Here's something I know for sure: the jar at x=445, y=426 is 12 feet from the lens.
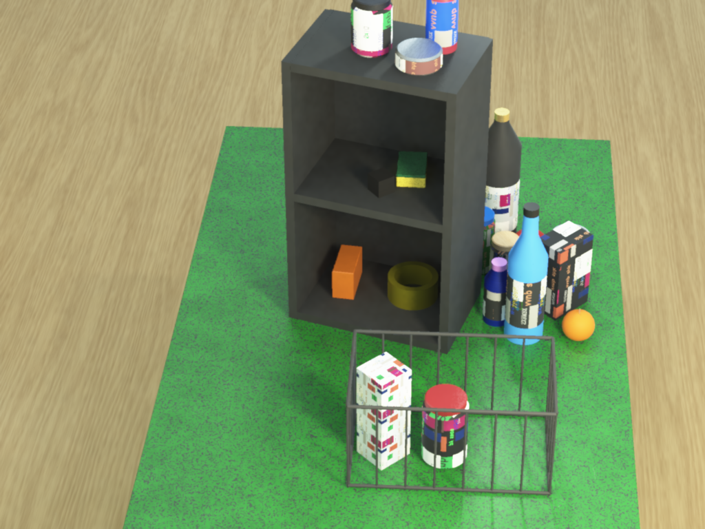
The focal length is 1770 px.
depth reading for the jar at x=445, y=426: 12 feet
